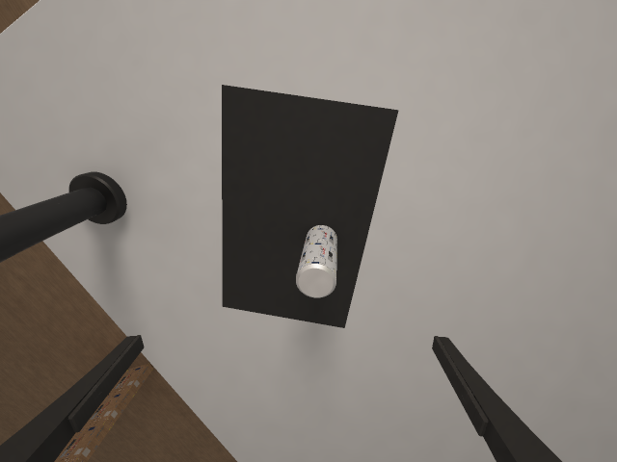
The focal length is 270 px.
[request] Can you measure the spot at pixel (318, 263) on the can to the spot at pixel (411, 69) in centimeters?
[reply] 28.2 cm
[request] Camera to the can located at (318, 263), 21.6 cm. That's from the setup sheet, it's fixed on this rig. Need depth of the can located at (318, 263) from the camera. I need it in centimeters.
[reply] 21.6 cm
